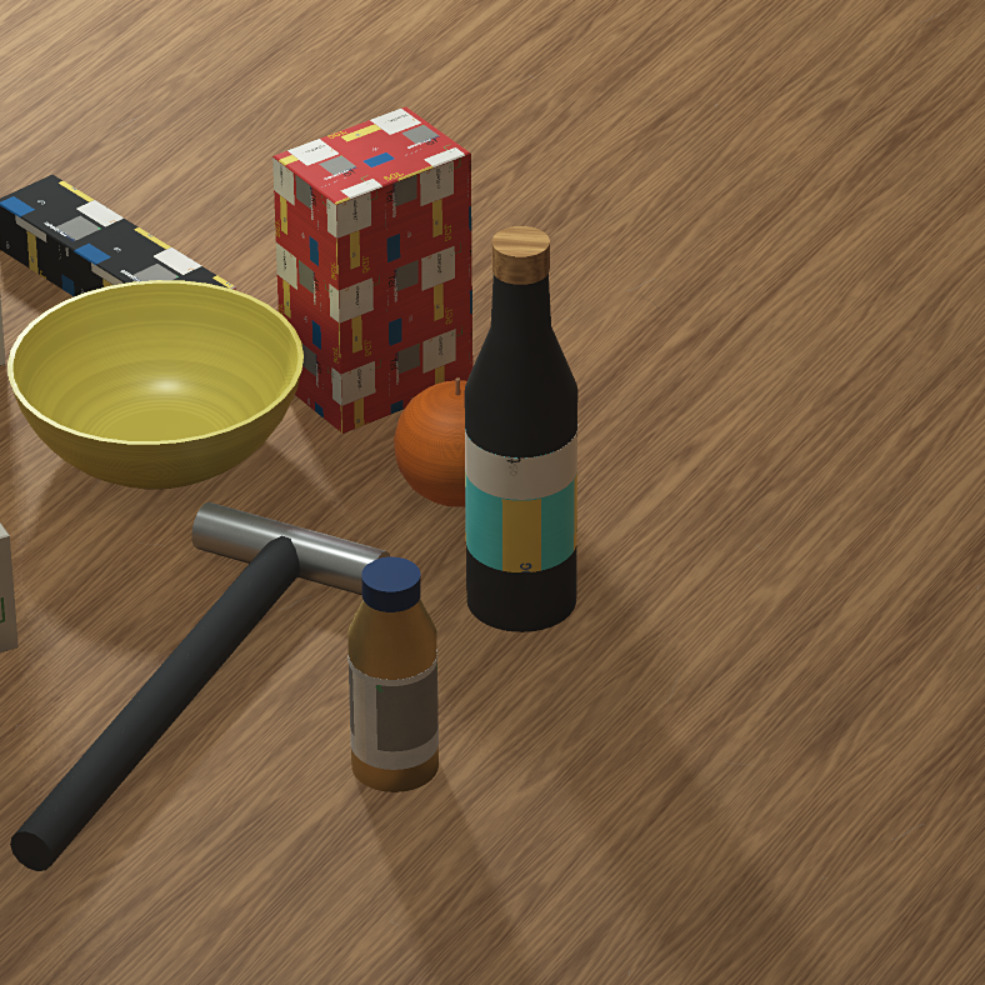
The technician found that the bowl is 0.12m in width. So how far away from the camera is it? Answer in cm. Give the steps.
Physical size = 12.0 cm (as stated)
Endpoints: (11, 385), (296, 385)
Size in pixels = 296 − 11 = 285 px
Focal length ≈ 4770 px
Depth = focal length × physical size / size in pixels = 4770 × 12.0 / 285 = 200.8 cm
